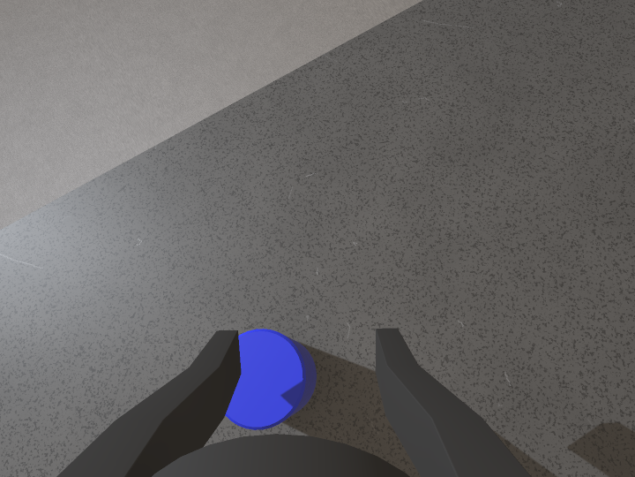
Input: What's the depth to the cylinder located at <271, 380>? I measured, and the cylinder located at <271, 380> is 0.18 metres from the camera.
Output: 0.18 metres
